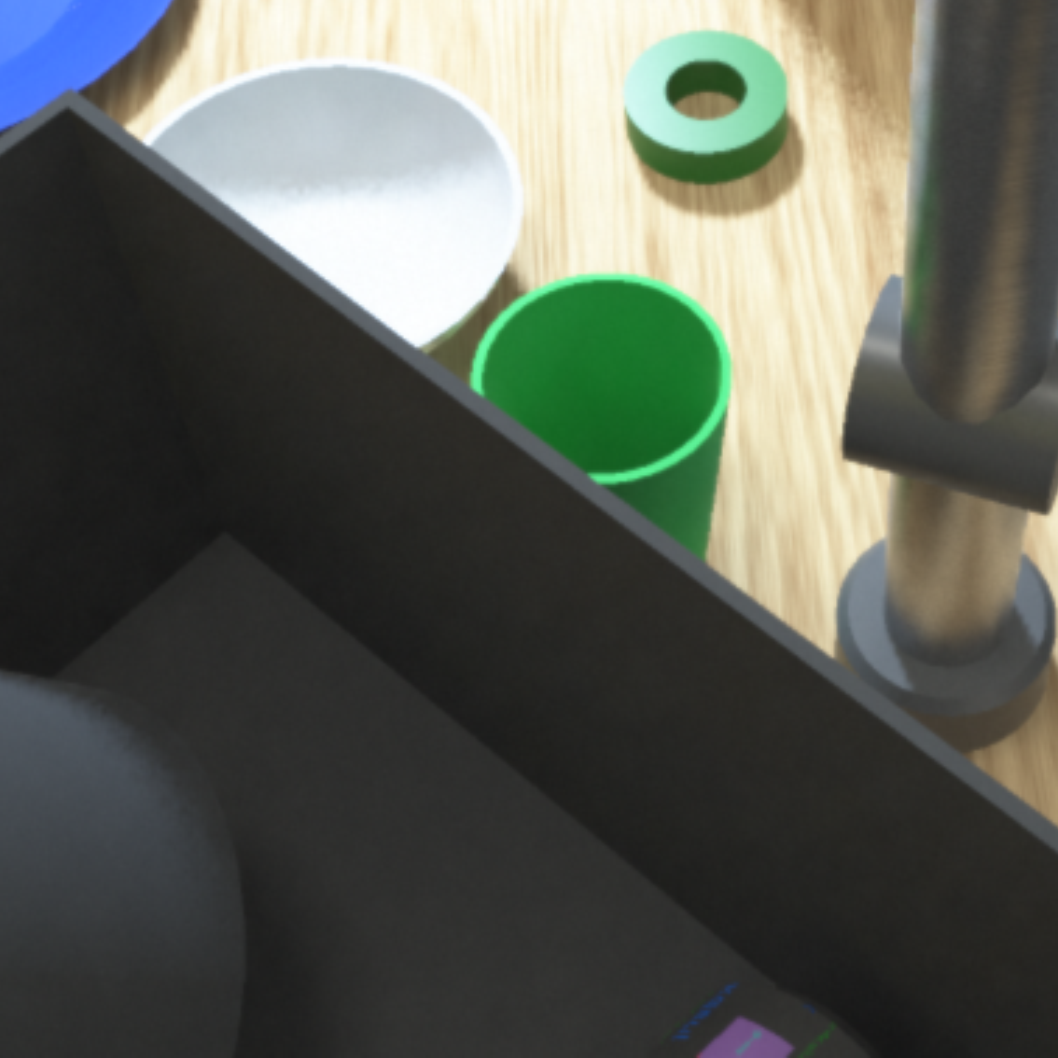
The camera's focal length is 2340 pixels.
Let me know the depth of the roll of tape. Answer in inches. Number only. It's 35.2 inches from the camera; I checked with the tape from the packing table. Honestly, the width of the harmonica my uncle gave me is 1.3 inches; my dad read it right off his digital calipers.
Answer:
35.2
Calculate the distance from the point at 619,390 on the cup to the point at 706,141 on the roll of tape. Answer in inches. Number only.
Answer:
6.1
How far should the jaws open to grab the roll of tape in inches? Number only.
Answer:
2.5
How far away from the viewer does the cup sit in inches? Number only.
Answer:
30.5
